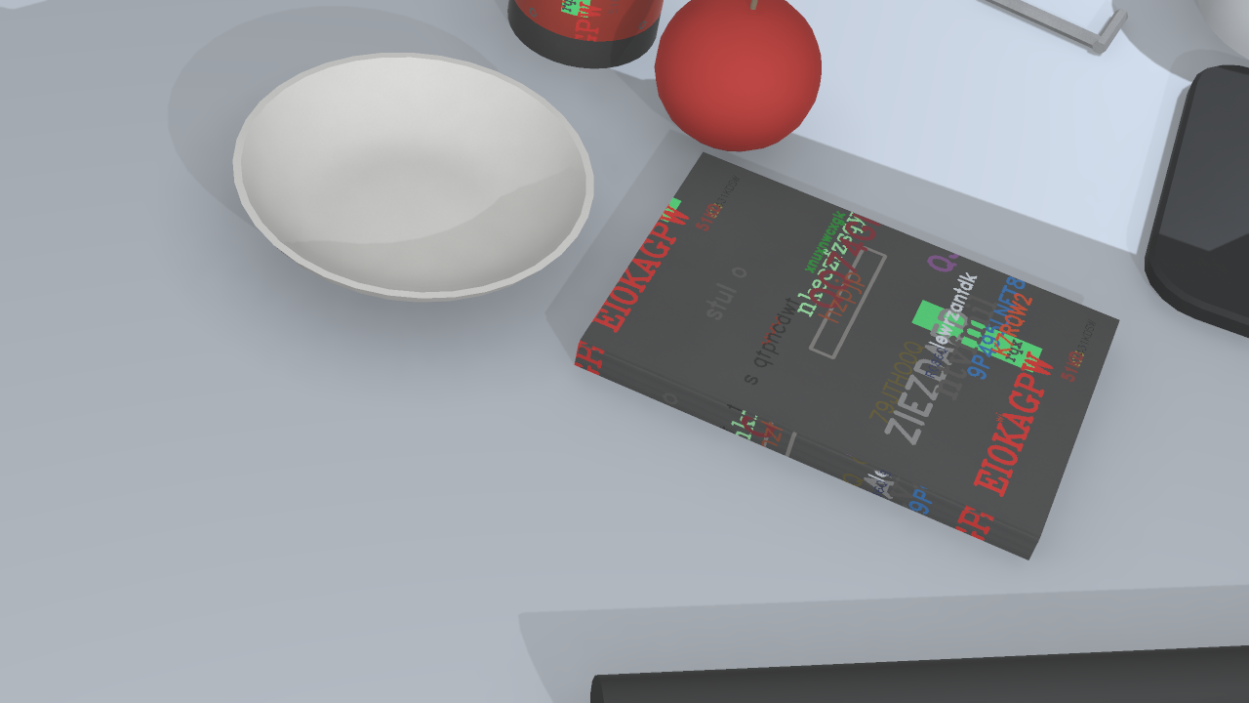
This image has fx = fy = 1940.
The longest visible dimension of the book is 0.178 m.
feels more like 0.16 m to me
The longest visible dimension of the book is 0.178 m.
